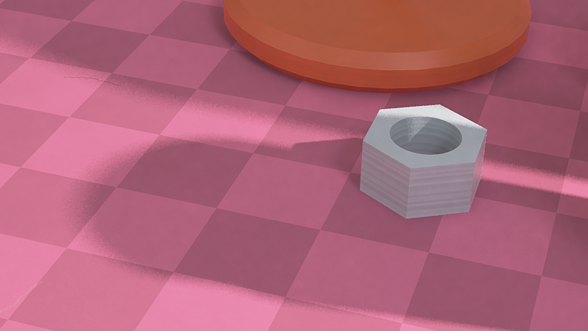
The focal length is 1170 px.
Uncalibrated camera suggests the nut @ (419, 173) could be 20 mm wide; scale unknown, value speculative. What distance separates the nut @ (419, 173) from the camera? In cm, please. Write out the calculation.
Physical size ≈ 4.1 cm
Opposite edges: (362, 154), (481, 169)
Apparent size = √((481 − 362)² + (169 − 154)²) = 120 px
Distance from the camera = focal length × physical size / apparent size = 1170 × 4.1 / 120 = 40.0 cm
